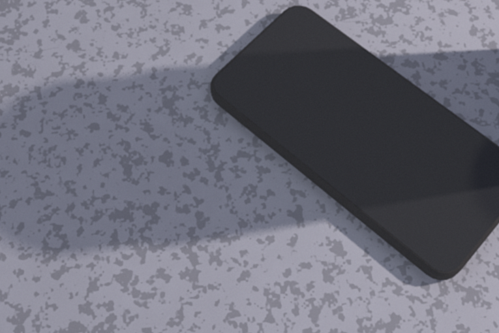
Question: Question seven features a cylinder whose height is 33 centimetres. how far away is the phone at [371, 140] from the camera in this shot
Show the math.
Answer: Actual size ≈ 14.5 cm
Edges: (253, 40), (490, 232)
Size in the image = √((490 - 253)² + (232 - 40)²) = 305 px
Focal length ≈ 710 px
Depth = focal length × actual size / size in the image = 710 × 14.5 / 305 = 33.8 cm
